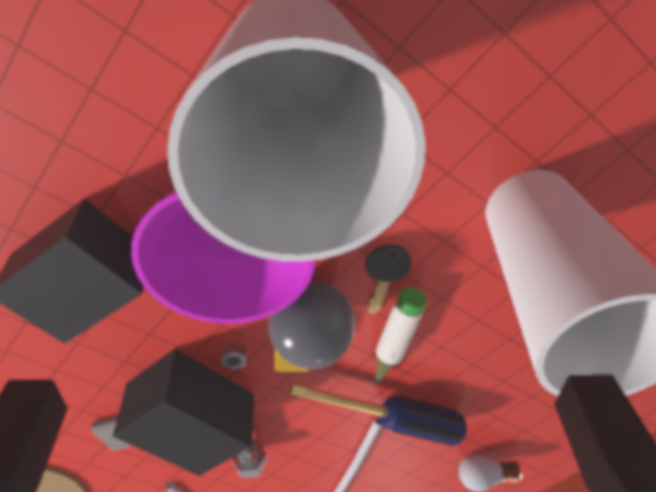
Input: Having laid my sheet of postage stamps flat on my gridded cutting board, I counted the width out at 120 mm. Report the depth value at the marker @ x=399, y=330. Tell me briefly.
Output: Around 353 mm.
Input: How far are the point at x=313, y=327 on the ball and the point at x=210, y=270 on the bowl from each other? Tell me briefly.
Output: Around 69 mm.
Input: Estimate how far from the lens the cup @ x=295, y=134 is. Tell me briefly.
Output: Approximately 251 mm.
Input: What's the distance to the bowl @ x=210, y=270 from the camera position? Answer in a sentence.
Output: It's roughly 320 mm from the lens.
